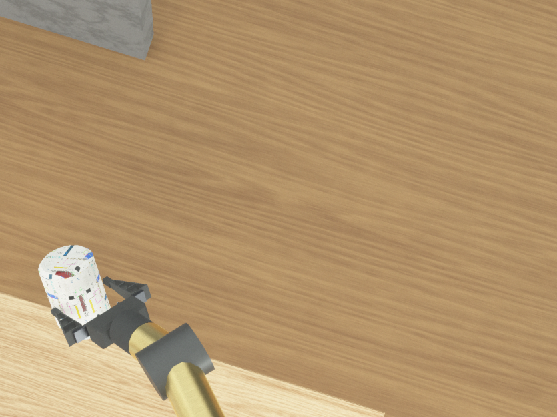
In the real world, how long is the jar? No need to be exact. 11 cm.
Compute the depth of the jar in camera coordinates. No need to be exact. 247 cm.
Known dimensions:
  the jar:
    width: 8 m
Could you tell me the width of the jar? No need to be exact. That 8 m doesn't fit this picture. I'd estimate 8 cm.
